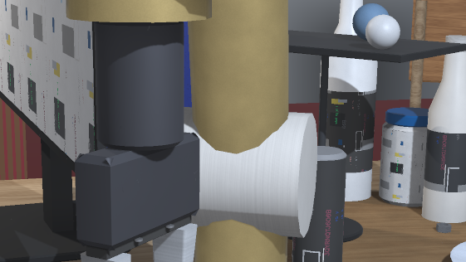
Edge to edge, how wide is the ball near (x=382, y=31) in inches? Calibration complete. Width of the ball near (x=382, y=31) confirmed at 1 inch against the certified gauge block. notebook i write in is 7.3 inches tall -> According to the information above, 1 inch.
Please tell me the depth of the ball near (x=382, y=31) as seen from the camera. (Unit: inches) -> Depth: 28.9 inches.
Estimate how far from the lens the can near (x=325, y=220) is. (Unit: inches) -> The camera is 28.3 inches from the can near (x=325, y=220).
